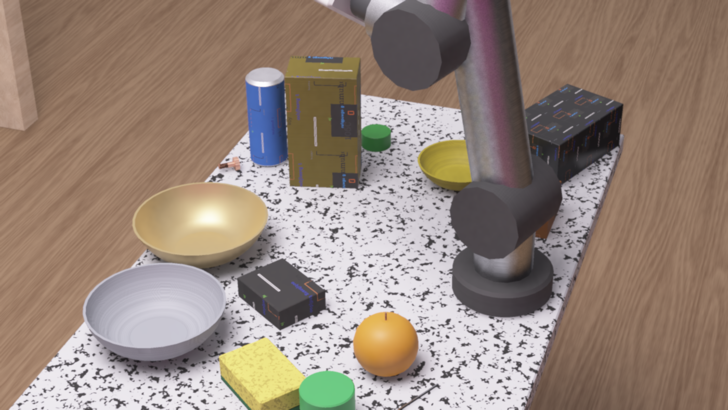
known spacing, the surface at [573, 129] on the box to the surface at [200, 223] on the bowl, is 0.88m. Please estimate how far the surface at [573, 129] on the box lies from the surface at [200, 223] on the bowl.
0.88m.
